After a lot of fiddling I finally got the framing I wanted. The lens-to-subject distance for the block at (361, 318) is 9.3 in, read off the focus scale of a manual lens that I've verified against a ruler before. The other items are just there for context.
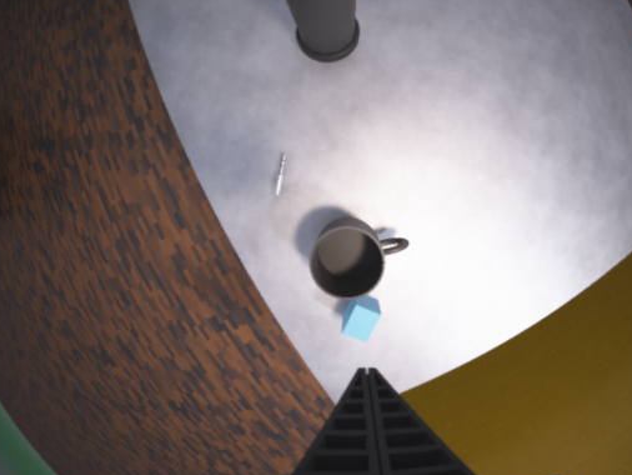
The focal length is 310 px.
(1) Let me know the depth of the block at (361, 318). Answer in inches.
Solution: It's 9.3 in, as stated.
